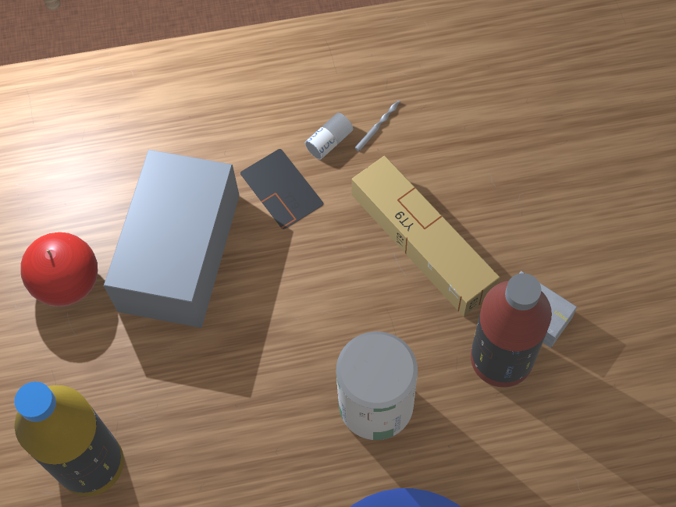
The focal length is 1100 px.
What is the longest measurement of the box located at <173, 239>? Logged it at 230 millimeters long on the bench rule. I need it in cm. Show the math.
Real size = 23.0 cm, as given
There's nothing to calculate: the length is 23.0 cm.
